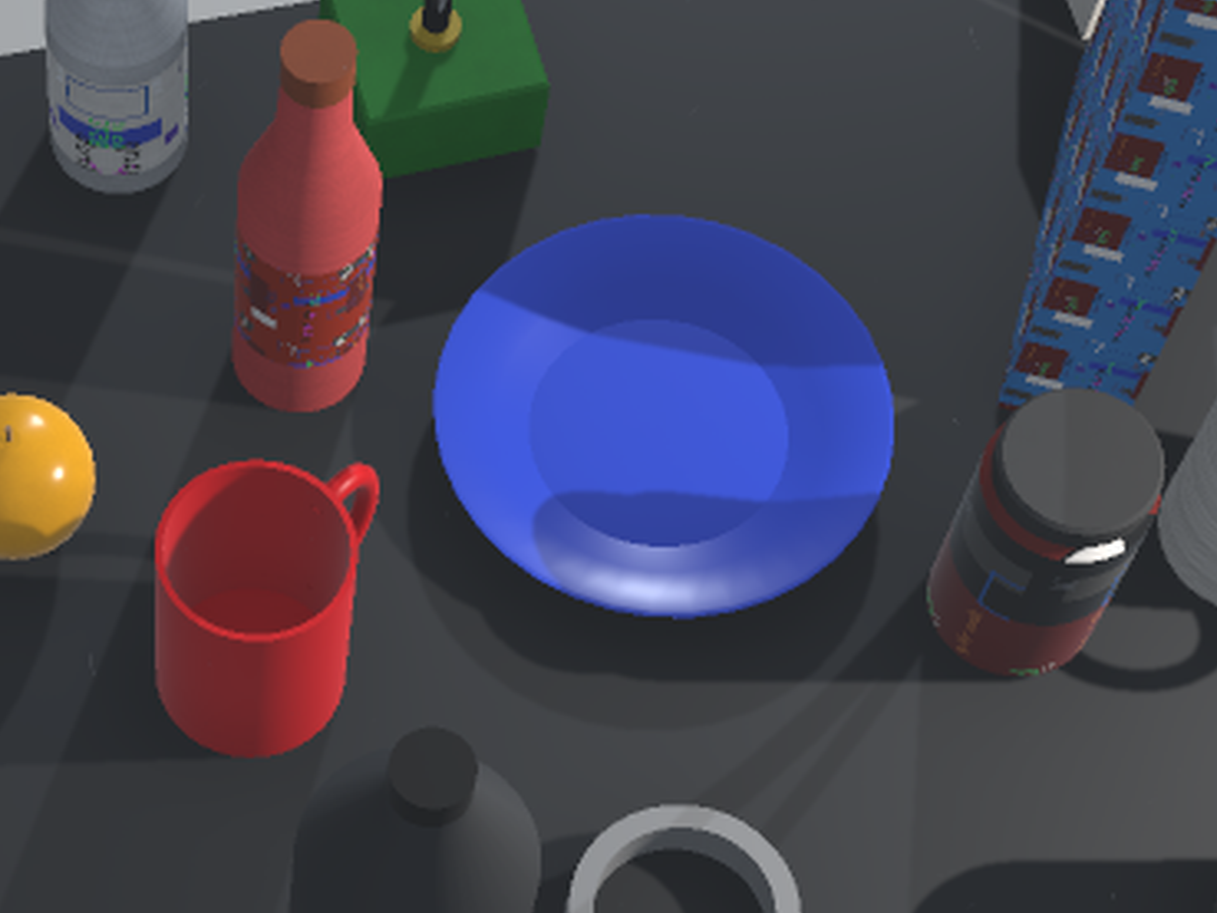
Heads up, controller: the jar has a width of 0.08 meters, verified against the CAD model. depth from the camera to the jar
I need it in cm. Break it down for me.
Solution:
Physical size = 8.0 cm (from the question)
Opposite edges: (968, 492), (1124, 571)
Apparent size = √((1124 - 968)² + (571 - 492)²) = 175 px
Focal length ≈ 3510 px
Depth = focal length · physical size / apparent size = 3510 · 8.0 / 175 = 160.5 cm
